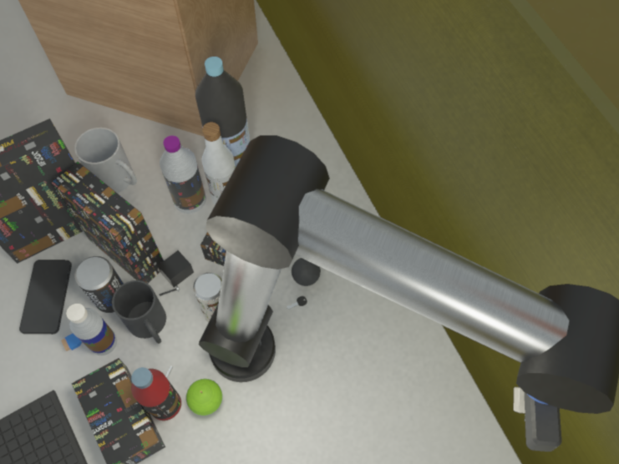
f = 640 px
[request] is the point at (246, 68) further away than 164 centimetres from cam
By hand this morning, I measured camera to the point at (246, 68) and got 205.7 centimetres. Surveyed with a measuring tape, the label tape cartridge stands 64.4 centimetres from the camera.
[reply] Yes
